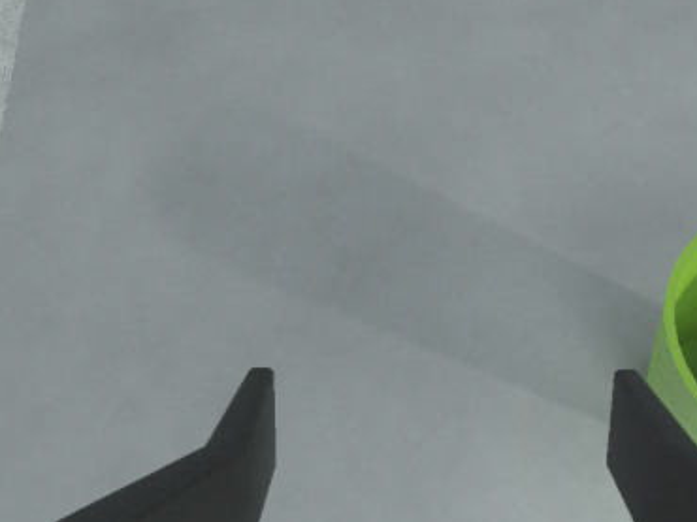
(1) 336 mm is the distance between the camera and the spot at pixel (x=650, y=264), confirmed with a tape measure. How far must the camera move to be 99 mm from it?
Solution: That comes to 237 mm.
